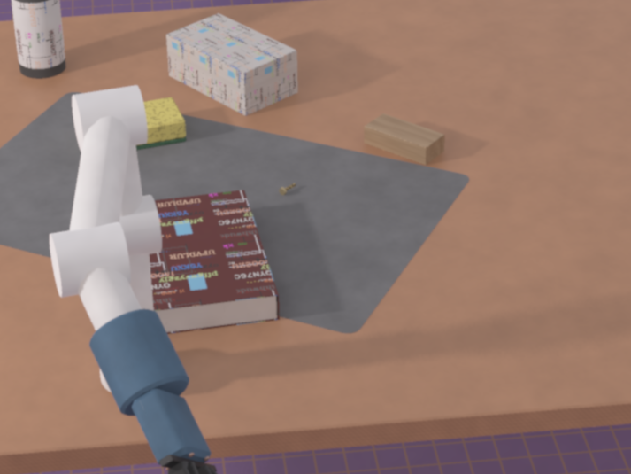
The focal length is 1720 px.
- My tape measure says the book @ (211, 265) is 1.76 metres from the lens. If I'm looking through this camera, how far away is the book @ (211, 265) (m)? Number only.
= 1.76
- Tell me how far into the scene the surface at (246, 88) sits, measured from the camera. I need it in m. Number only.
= 2.07
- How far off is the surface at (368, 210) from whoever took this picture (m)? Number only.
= 1.9
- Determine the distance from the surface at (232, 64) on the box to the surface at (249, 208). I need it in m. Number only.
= 0.29
